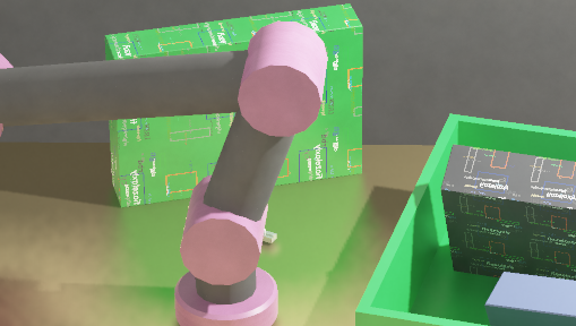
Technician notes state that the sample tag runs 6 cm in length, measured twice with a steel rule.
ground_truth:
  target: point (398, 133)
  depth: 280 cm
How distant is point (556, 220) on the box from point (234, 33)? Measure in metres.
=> 0.35 meters
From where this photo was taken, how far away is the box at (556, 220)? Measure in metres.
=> 2.25 meters
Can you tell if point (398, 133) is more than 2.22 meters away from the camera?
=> yes
